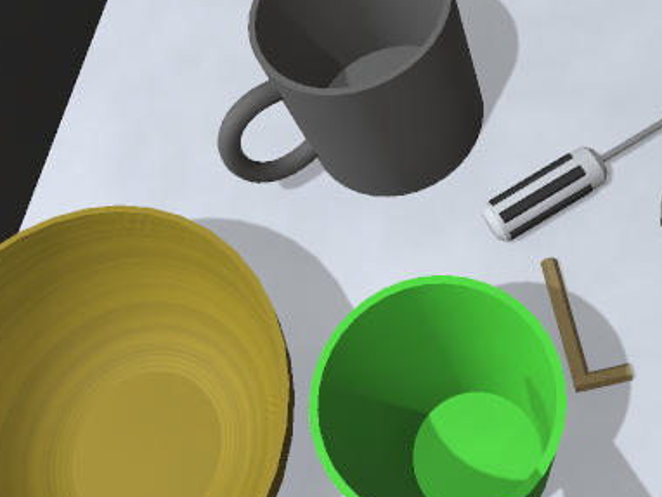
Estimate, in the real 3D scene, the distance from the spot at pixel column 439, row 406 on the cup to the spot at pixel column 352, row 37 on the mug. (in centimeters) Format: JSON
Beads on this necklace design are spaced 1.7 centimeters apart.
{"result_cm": 18.6}
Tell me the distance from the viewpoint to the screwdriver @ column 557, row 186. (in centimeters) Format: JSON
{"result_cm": 39.5}
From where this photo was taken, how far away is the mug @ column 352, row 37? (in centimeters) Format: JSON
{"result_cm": 45.7}
